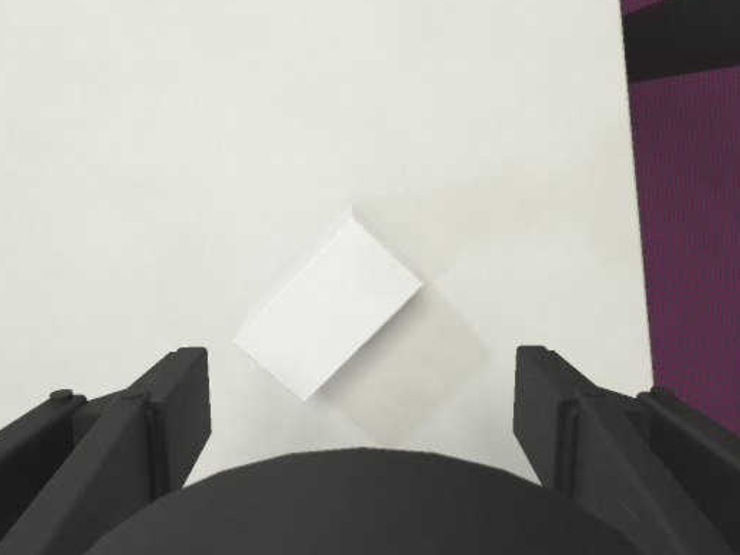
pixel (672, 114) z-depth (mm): 1055
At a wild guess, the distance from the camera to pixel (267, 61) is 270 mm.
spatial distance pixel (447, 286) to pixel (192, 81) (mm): 165
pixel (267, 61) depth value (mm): 276
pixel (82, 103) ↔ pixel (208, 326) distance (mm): 127
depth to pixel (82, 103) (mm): 276
